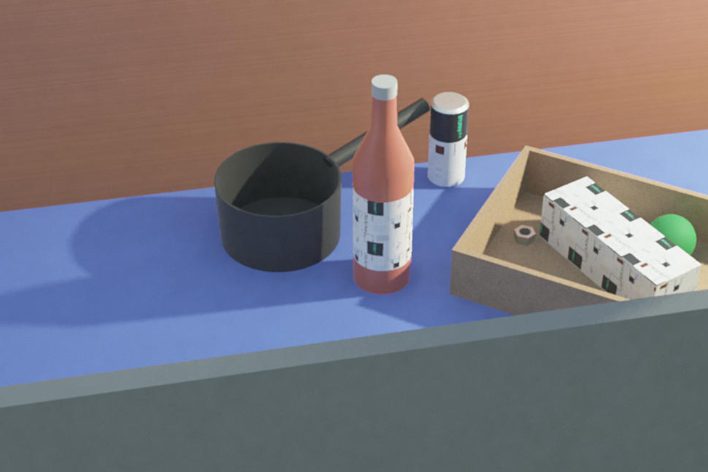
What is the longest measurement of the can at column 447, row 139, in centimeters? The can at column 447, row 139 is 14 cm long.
Along its longest axis, the can at column 447, row 139 measures 14 cm.
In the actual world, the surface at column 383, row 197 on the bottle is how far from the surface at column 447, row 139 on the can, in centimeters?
Between the surface at column 383, row 197 on the bottle and the surface at column 447, row 139 on the can, the distance is 26 cm.
